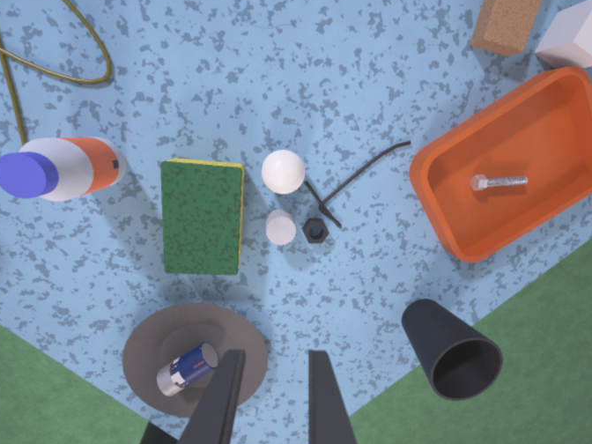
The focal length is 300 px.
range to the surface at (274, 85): 29 centimetres
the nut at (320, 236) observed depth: 33 centimetres
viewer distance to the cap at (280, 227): 30 centimetres
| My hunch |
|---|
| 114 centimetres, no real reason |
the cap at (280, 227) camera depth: 30 centimetres
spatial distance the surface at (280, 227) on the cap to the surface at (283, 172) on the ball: 6 centimetres
